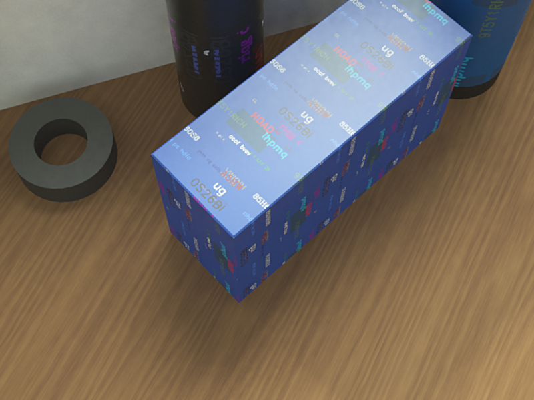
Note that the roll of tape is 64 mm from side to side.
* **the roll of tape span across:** 64 mm
